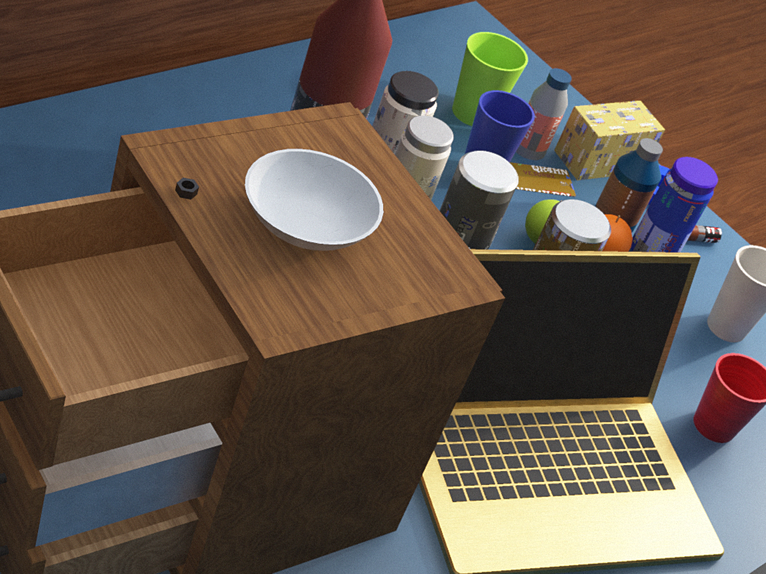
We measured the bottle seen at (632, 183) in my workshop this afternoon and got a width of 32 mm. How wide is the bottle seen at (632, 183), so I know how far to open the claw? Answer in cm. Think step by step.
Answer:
Actual span = 3.2 cm, as given
So the width is 3.2 cm.
